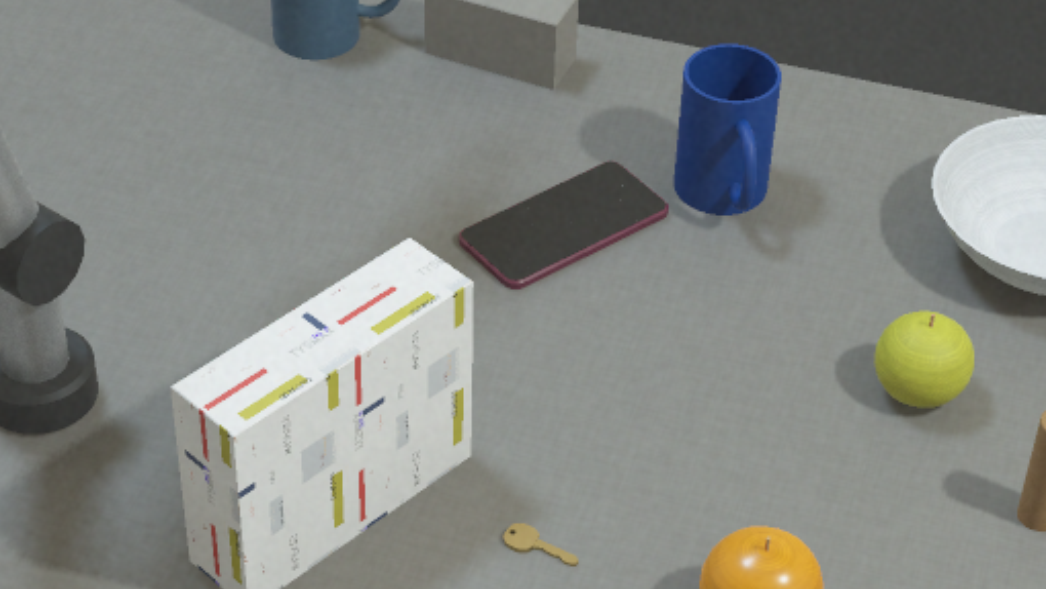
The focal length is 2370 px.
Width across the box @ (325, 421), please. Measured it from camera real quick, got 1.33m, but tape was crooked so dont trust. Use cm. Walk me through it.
Depth ~ 145.0 cm
Endpoints: (184, 516), (472, 315)
Span in the image = sqrt((472 - 184)**2 + (516 - 315)**2) = 351 px
Physical span = depth * span in the image / focal length = 145.0 * 351 / 2370 = 21.5 cm
